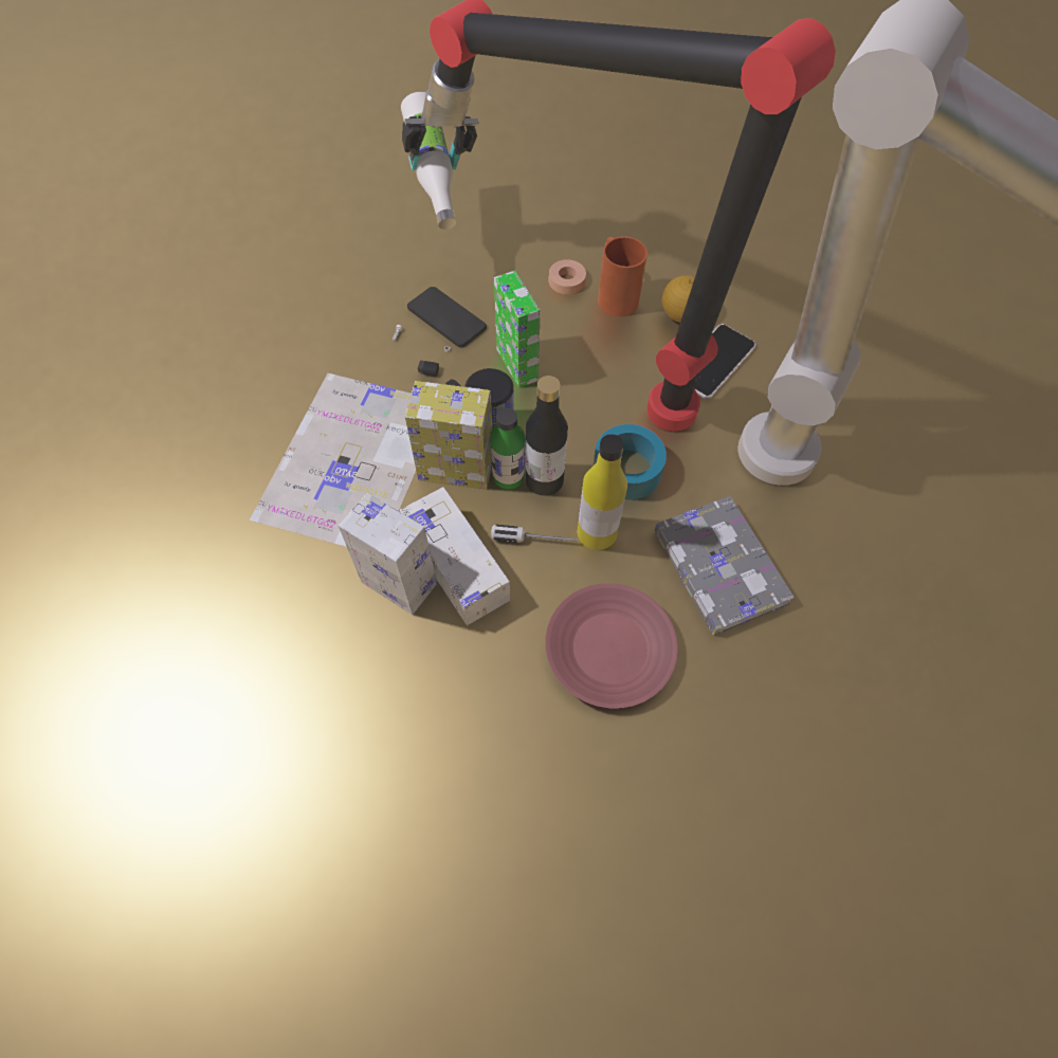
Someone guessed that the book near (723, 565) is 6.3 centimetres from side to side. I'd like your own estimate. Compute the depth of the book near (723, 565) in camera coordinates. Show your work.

Physical size ≈ 13.3 cm
Endpoints: (684, 585), (760, 542)
Apparent size = sqrt((760 - 684)^2 + (585 - 542)^2) = 87 px
Focal length ≈ 810 px
Distance from the camera = focal length * physical size / apparent size = 810 * 13.3 / 87 = 123.8 cm
